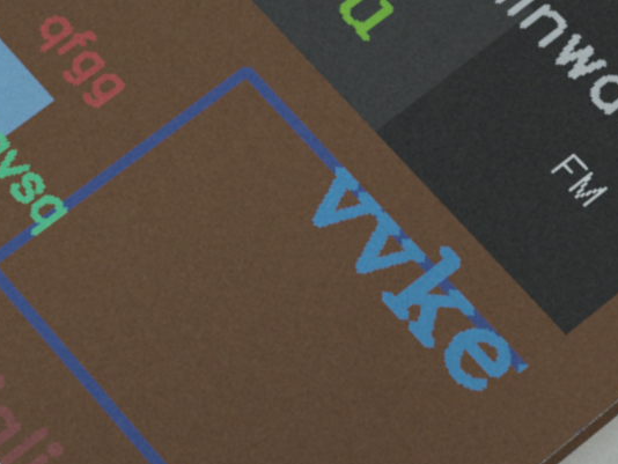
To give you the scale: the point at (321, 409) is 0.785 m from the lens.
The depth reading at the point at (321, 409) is 0.785 m.
